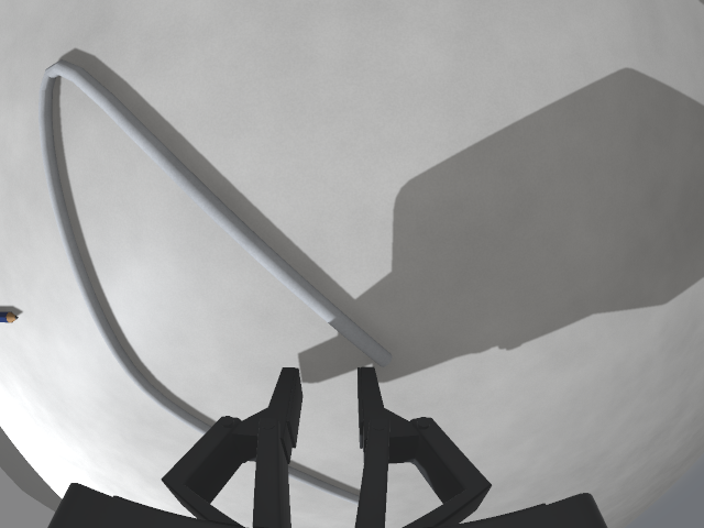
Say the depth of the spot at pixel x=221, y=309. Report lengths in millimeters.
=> 127 millimetres
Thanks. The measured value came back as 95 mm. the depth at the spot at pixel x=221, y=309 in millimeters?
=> 95 millimetres
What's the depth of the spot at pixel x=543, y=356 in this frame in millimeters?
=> 104 millimetres
